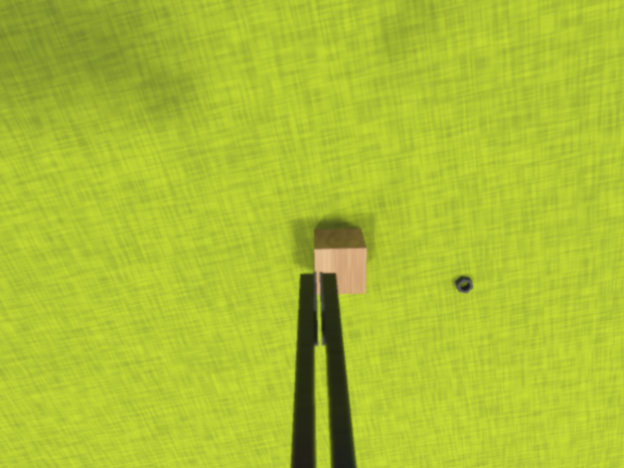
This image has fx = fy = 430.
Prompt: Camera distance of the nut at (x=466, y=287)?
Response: Roughly 281 millimetres

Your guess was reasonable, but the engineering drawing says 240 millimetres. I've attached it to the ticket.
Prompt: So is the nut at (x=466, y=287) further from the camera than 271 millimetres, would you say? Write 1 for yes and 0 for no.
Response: 0

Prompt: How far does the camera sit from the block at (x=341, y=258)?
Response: Roughly 207 millimetres

